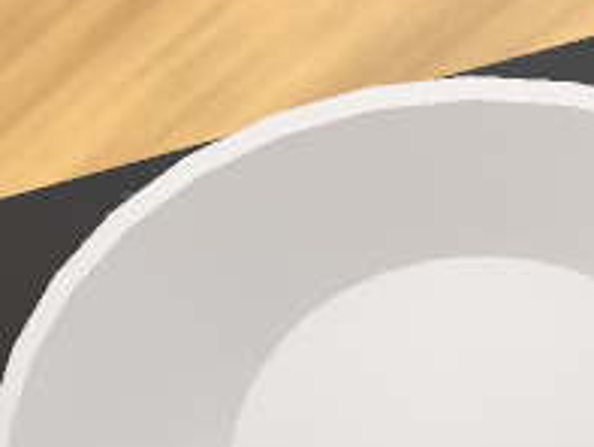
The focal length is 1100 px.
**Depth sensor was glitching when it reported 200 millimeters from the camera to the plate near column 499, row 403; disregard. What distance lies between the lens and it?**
171 millimeters

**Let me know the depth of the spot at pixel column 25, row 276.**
180 millimeters

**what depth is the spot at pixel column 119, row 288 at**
156 millimeters

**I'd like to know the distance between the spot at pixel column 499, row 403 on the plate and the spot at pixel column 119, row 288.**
61 millimeters

